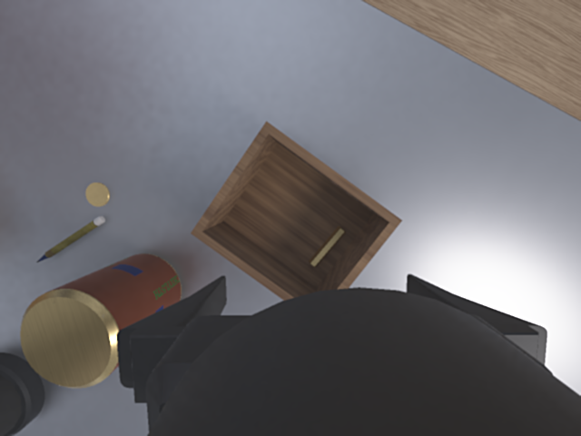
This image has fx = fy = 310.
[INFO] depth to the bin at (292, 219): 30 centimetres
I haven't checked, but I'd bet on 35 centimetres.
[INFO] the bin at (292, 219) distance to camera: 30 centimetres
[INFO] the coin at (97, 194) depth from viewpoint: 31.2 centimetres
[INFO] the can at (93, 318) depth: 21 centimetres
